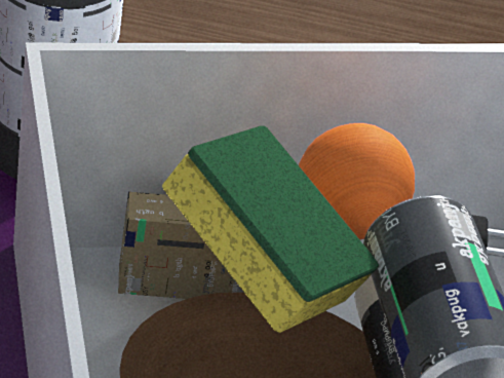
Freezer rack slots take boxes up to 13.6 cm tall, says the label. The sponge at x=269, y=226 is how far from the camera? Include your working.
Physical span ≈ 11.7 cm
Edge pixels: (203, 143), (334, 306)
Span in pixels = √((334 − 203)² + (306 − 143)²) = 209 px
Focal length ≈ 1530 px
Distance from the camera = focal length × physical span / span in pixels = 1530 × 11.7 / 209 = 85.7 cm
